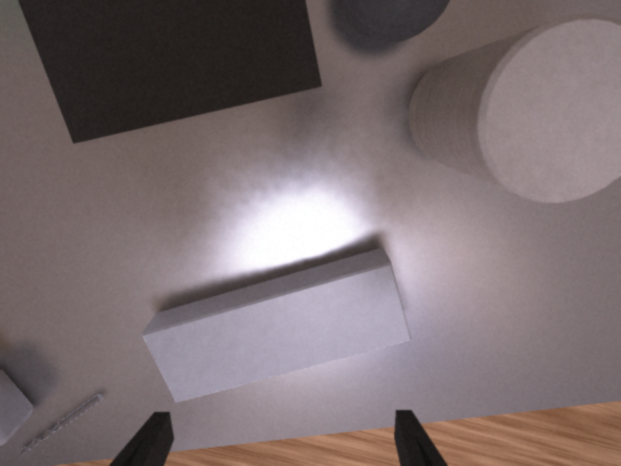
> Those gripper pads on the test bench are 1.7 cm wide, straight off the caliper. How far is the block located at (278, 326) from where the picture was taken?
approx. 16.6 cm
